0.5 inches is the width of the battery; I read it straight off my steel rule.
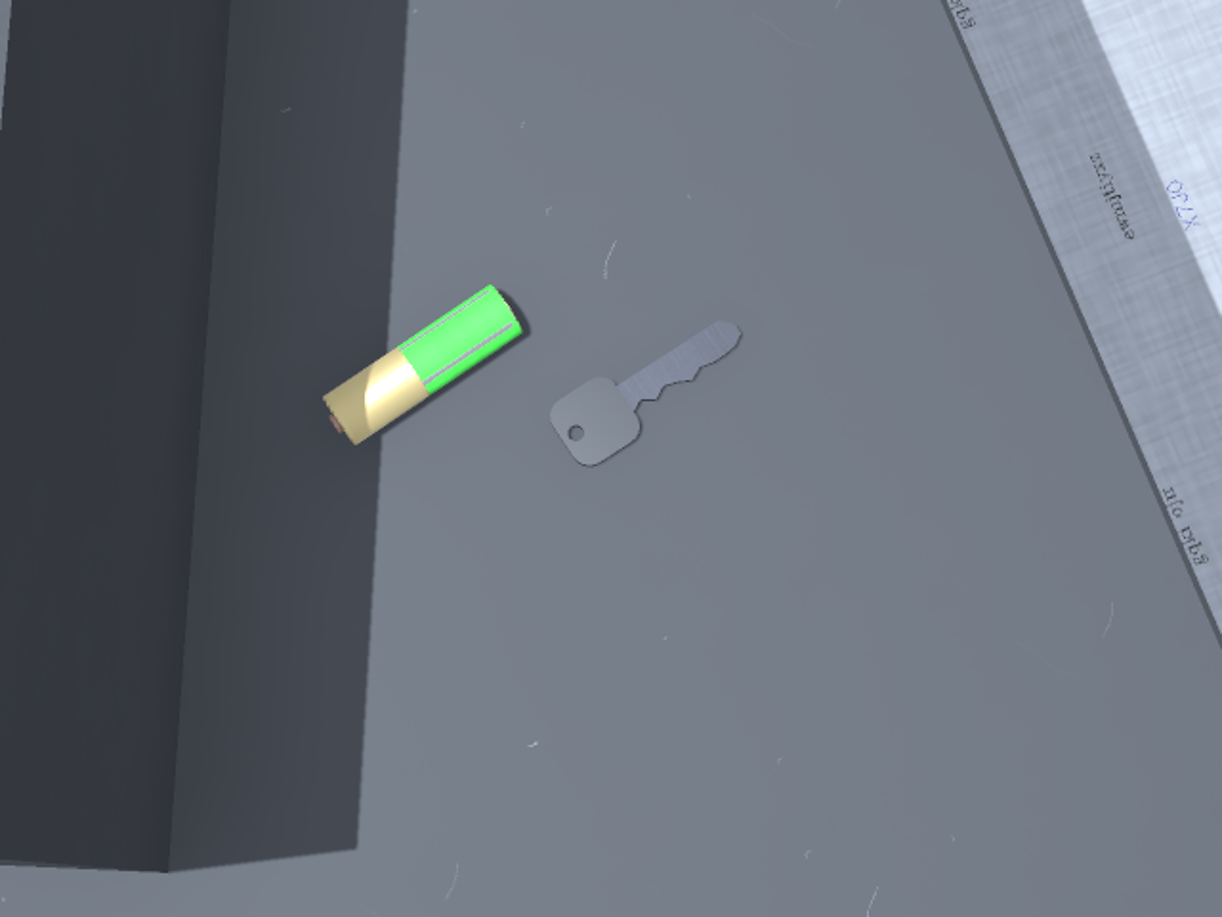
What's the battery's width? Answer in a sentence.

For the battery, the width is 0.5 inches.

